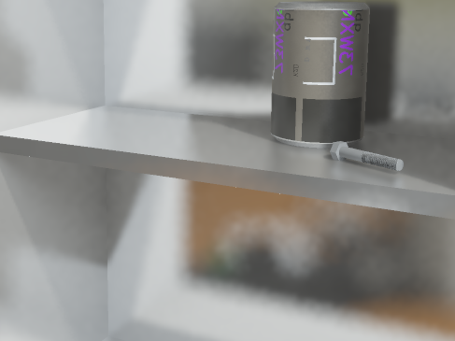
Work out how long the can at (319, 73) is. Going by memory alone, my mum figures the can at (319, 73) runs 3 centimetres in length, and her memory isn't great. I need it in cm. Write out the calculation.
Depth: about 54.7 cm
Edges: (318, 147), (321, 2)
Apparent span = sqrt((321 - 318)^2 + (147 - 2)^2) = 145 px
Focal length: about 730 px
True span = depth * apparent span / focal length = 54.7 * 145 / 730 = 10.9 cm
